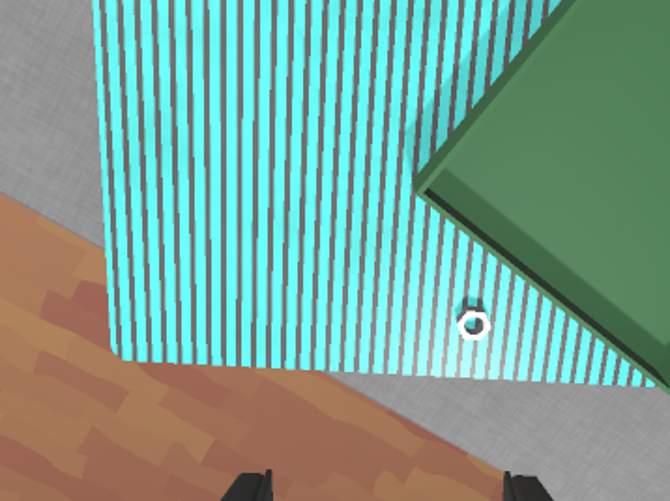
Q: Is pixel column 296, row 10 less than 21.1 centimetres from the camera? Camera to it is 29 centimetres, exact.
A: No
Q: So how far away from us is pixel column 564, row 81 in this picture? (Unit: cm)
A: Around 29 centimetres
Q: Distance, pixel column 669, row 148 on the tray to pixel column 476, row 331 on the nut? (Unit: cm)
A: Around 10.3 centimetres
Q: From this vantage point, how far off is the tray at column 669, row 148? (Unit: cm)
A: Around 29.5 centimetres
